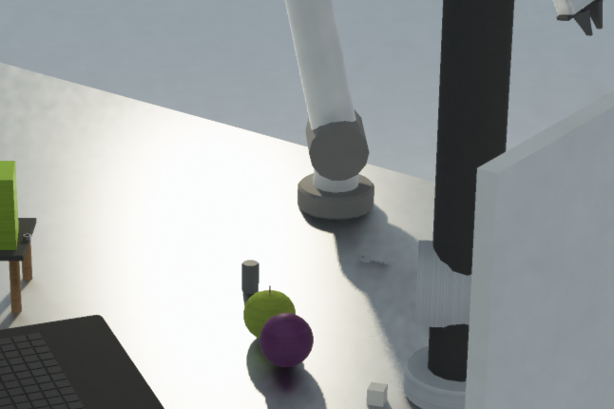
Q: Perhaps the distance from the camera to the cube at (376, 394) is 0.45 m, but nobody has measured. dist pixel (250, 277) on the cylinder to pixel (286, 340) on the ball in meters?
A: 0.23
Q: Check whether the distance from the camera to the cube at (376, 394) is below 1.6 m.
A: no
